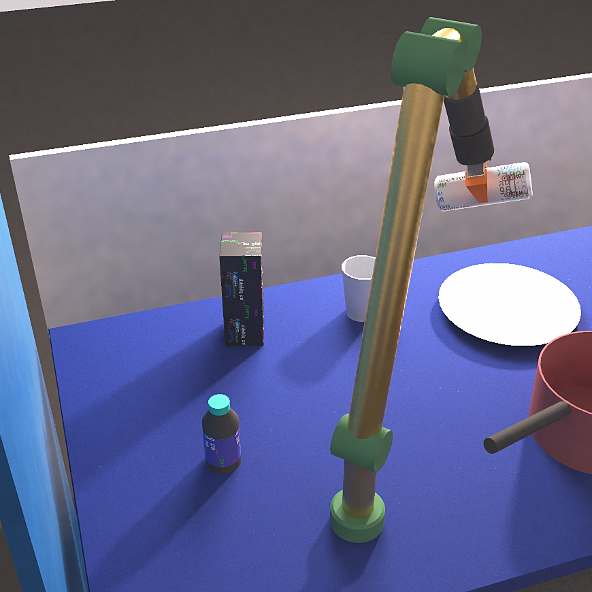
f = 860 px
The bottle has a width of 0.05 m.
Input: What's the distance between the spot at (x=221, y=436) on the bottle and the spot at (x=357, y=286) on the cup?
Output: Around 0.4 m.
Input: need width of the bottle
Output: 0.05 m.
